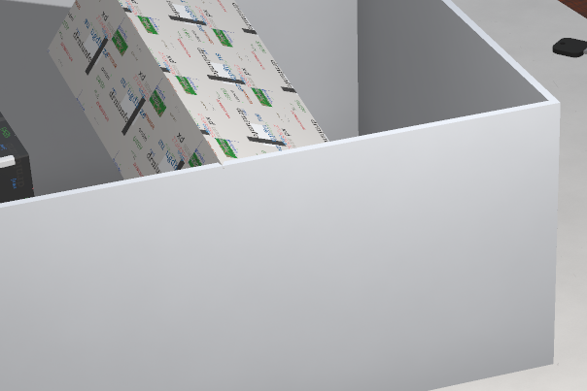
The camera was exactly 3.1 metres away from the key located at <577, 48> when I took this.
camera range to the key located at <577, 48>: 3.1 metres
